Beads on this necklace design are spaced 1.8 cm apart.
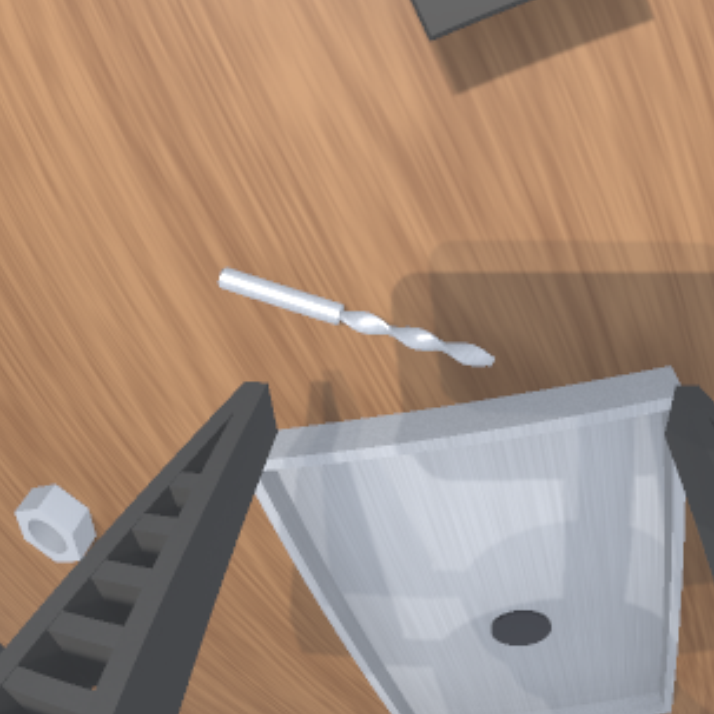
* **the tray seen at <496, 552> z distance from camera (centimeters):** 17.6
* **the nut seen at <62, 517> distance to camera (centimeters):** 19.6
